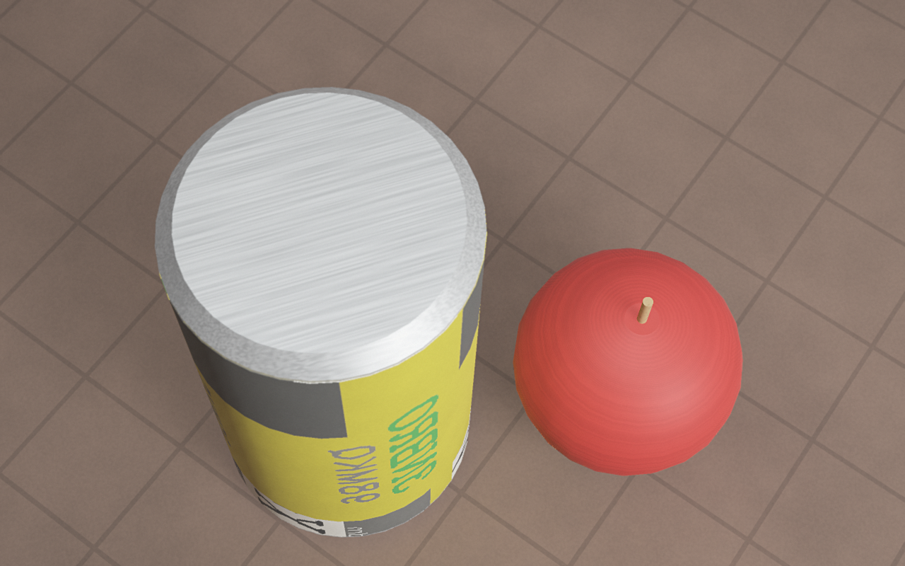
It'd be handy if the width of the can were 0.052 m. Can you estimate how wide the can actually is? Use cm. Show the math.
Depth ≈ 27.5 cm
Endpoints: (196, 365), (485, 249)
Span in pixels = sqrt((485 - 196)^2 + (365 - 249)^2) = 311 px
Focal length ≈ 1370 px
Real span = depth * span in pixels / focal length = 27.5 * 311 / 1370 = 6.2 cm
